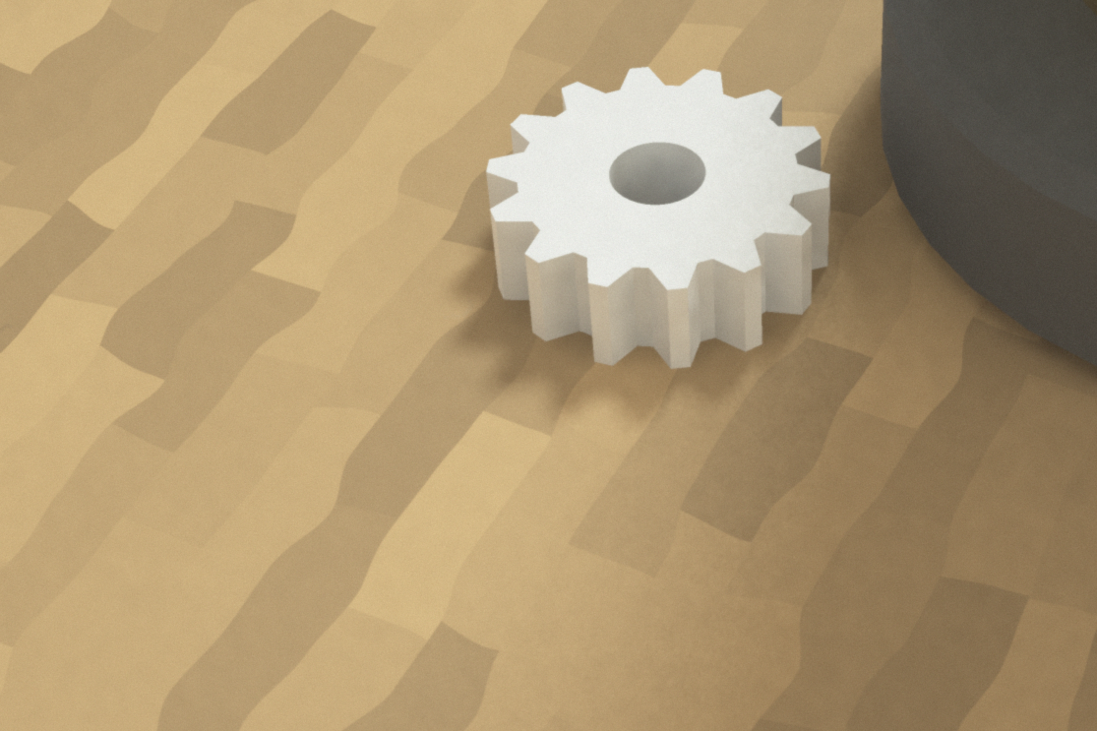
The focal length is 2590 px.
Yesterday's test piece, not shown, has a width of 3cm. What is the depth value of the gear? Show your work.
Physical span: about 5.2 cm
Edges: (491, 215), (829, 220)
Span in the image = sqrt((829 - 491)^2 + (220 - 215)^2) = 338 px
Distance = focal length * physical span / span in the image = 2590 * 5.2 / 338 = 39.8 cm
